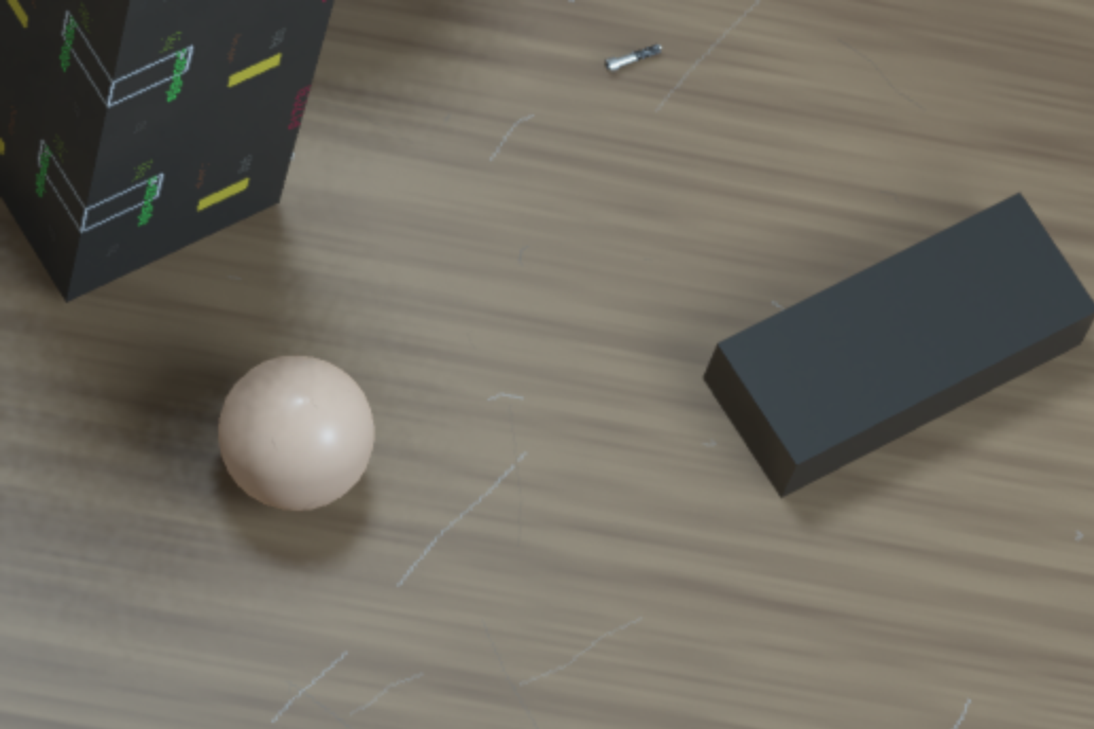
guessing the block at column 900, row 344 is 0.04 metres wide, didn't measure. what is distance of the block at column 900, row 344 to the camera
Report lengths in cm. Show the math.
Actual size ≈ 4.6 cm
Endpoints: (863, 270), (937, 416)
Size in the image = √((937 − 863)² + (416 − 270)²) = 164 px
Focal length ≈ 6320 px
Depth = focal length × actual size ÷ size in the image = 6320 × 4.6 ÷ 164 = 177.3 cm
